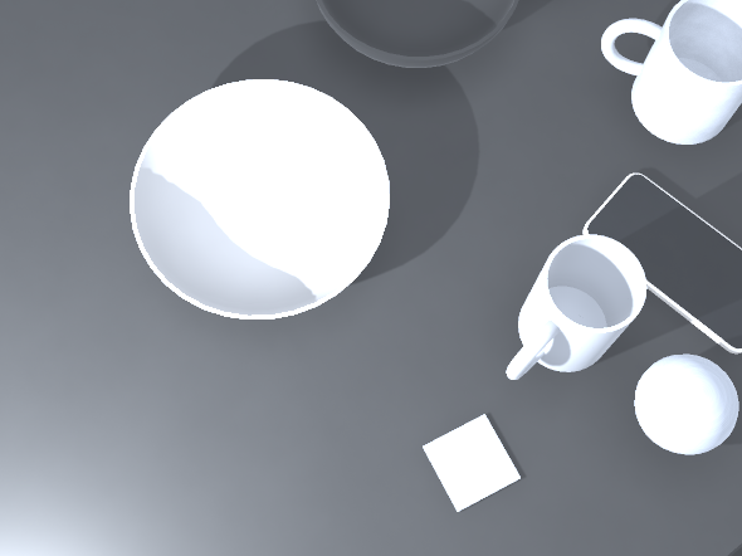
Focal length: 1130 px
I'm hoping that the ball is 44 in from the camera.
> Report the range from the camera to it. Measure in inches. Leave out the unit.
28.6
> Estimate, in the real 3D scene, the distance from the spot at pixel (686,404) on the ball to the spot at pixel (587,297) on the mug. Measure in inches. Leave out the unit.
4.6
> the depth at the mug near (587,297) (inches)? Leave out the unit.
32.1
